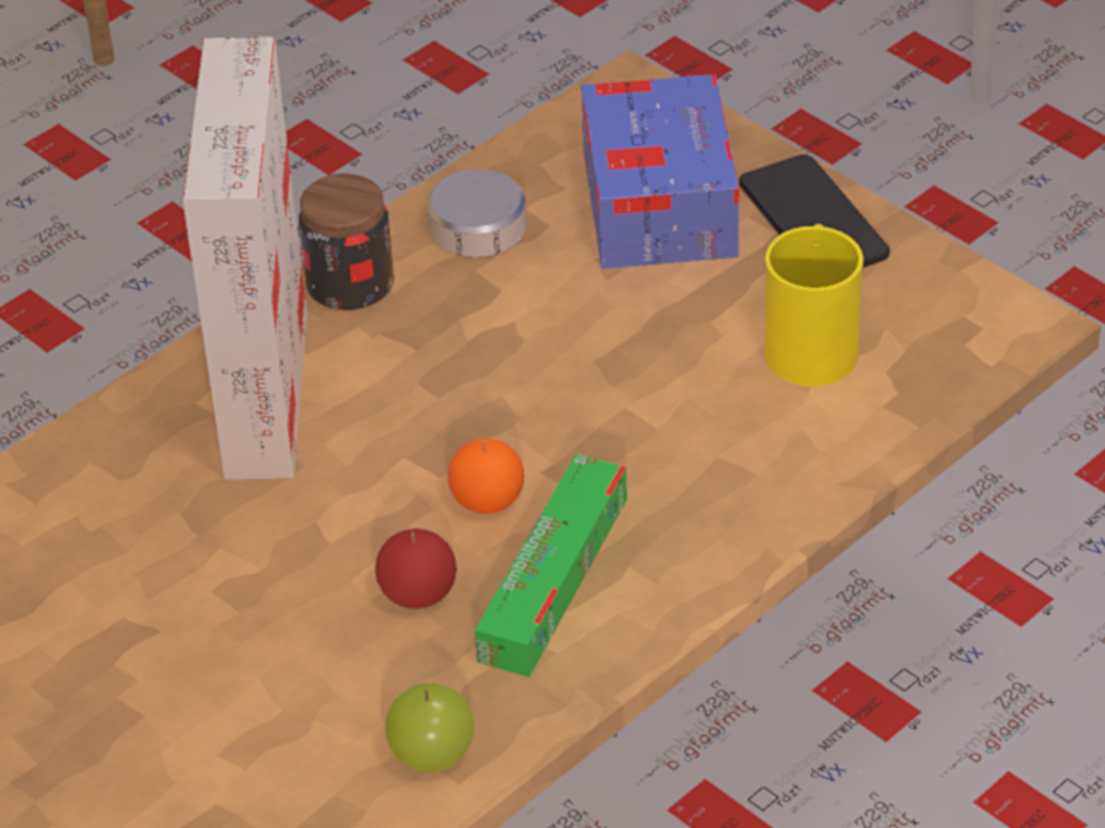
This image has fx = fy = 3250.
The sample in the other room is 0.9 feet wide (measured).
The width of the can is 0.3 feet.
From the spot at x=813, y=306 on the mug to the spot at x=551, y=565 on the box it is 1 foot.
